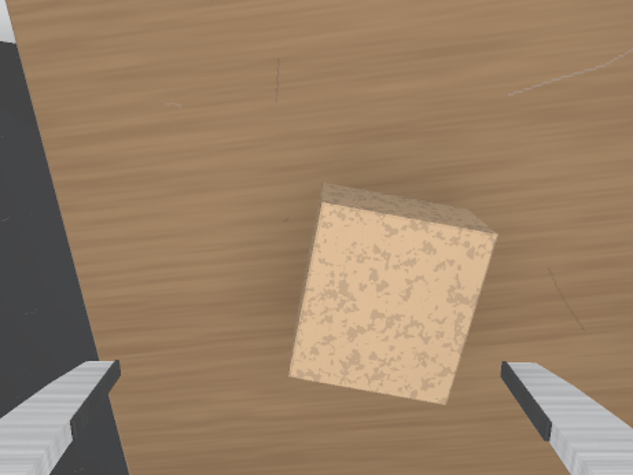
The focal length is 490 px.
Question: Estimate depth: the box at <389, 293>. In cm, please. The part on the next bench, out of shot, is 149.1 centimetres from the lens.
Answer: Around 15.5 centimeters.

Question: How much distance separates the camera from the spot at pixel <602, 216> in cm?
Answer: The spot at pixel <602, 216> sits about 18.3 centimeters away.

